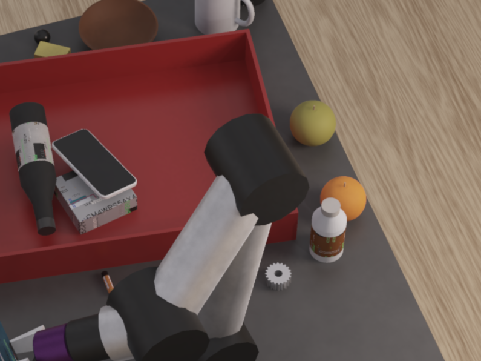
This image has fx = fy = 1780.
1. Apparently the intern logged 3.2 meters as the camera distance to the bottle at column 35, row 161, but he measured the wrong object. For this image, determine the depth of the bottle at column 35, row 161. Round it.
2.9 meters.
